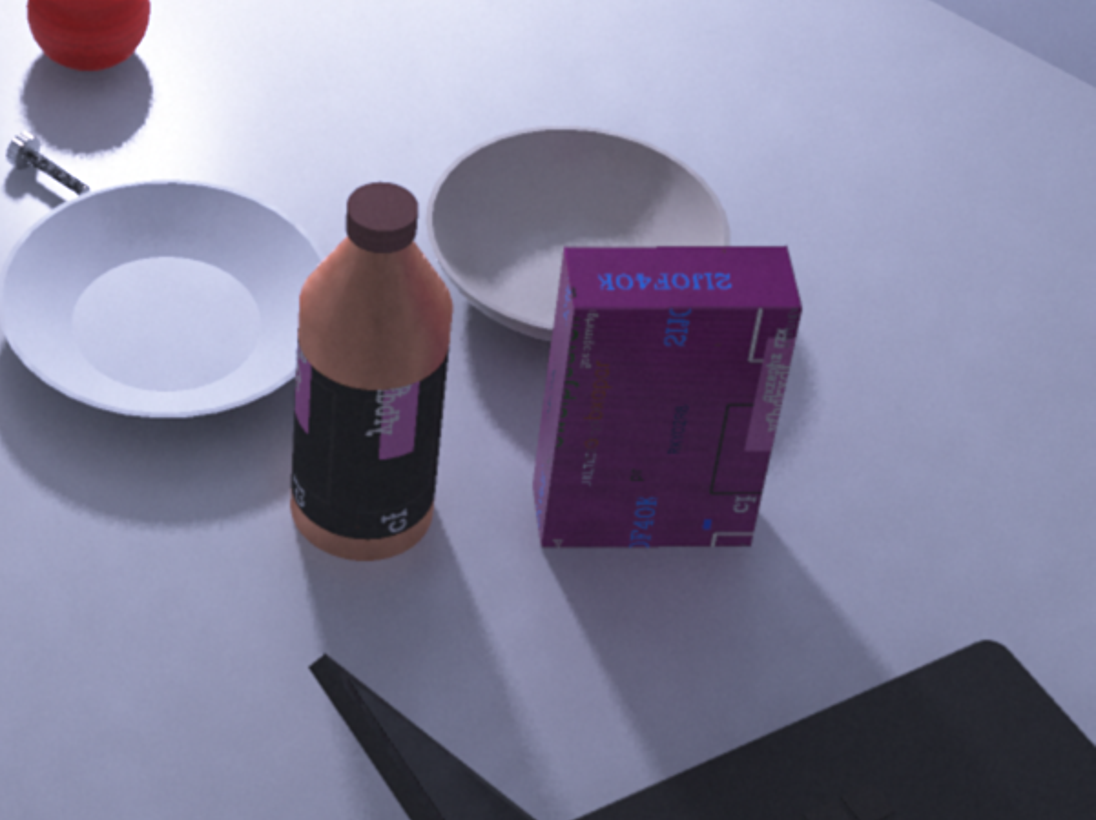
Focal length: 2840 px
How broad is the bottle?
roughly 0.06 m
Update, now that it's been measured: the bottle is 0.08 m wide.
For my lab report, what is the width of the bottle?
0.08 m
